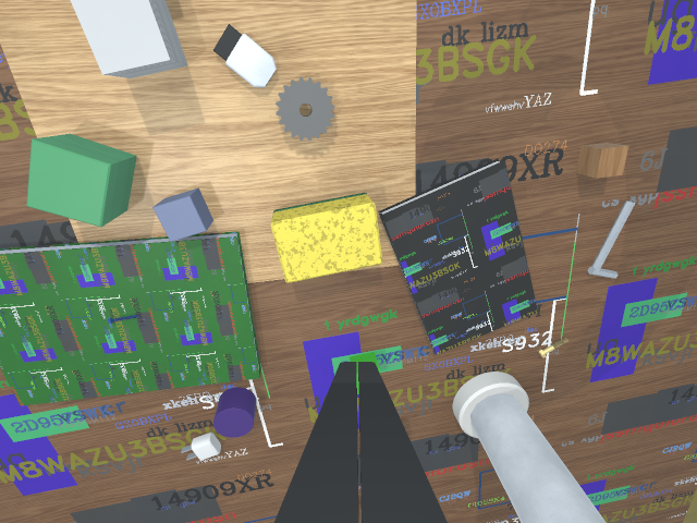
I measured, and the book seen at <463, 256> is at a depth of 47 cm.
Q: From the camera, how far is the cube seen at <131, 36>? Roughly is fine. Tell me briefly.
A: The distance from the camera to the cube seen at <131, 36> is 30 cm.
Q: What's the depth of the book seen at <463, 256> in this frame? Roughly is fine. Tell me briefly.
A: The z-distance from the camera to the book seen at <463, 256> is 47 cm.
